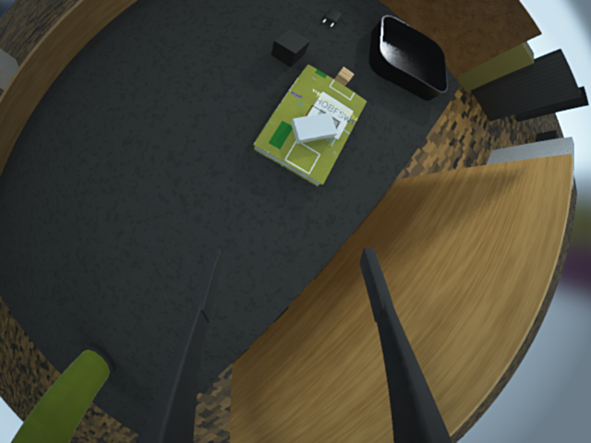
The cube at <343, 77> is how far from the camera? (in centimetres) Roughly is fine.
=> 37
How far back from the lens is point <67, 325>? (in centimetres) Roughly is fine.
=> 30
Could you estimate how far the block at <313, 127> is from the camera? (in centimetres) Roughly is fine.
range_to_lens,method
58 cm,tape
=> 58
